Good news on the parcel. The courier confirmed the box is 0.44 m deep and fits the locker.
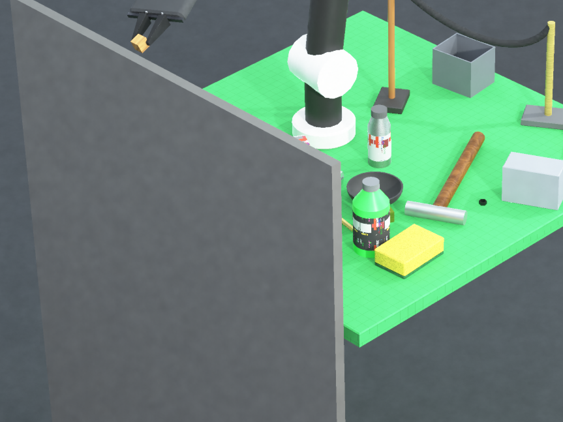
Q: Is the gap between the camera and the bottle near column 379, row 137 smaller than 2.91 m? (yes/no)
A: no
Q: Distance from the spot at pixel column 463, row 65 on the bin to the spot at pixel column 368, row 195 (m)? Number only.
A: 0.58
